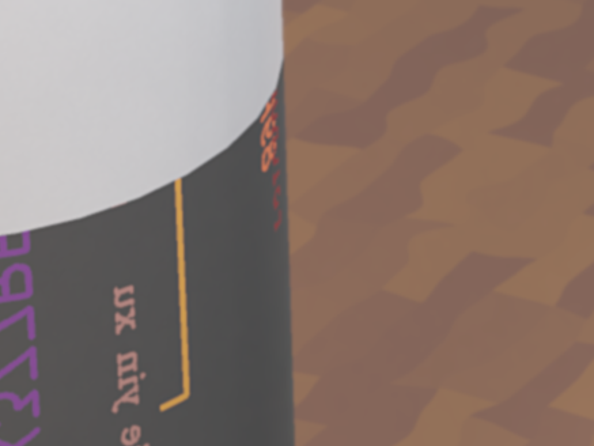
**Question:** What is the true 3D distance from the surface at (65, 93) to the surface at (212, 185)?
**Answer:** 28 millimeters

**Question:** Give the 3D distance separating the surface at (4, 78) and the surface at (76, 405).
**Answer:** 44 millimeters

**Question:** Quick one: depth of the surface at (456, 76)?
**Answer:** 946 millimeters

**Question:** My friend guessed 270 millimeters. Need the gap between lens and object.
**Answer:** 946 millimeters

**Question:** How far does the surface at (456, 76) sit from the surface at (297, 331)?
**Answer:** 93 millimeters

